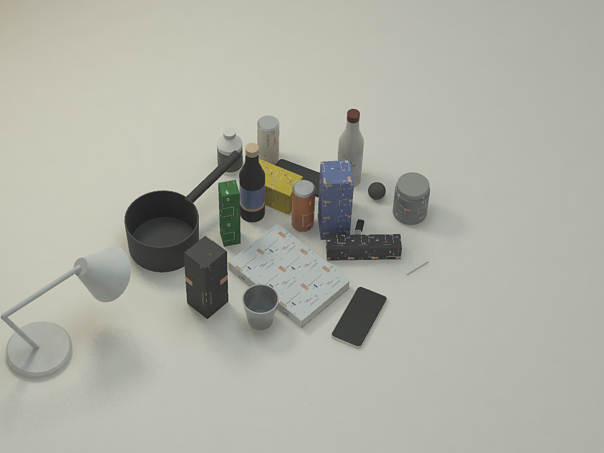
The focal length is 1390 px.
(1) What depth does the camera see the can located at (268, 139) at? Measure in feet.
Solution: 10.9 ft
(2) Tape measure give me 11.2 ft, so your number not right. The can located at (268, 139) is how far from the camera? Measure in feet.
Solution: 11.2 ft
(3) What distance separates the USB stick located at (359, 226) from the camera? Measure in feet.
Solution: 11.1 ft
